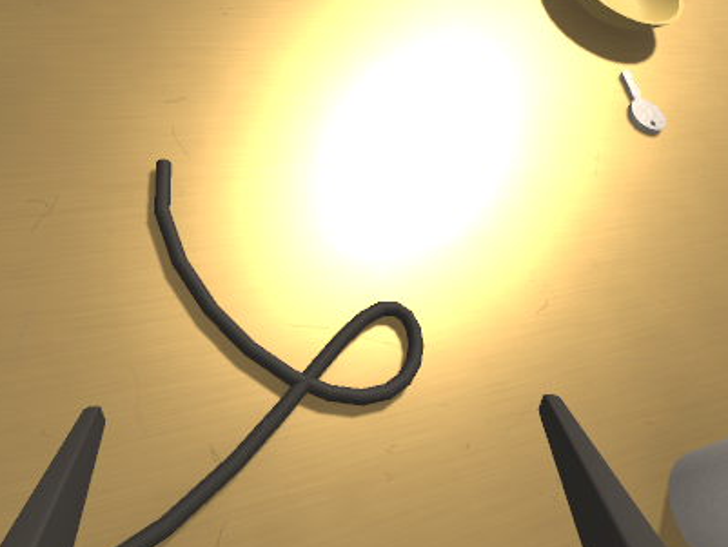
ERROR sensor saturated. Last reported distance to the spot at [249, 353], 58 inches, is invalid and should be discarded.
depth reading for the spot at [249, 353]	8 inches
